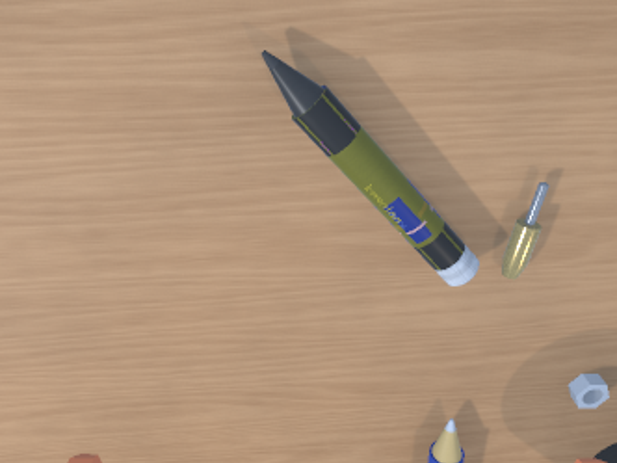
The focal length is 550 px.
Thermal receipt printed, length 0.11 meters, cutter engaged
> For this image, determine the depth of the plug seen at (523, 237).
0.222 meters or so.
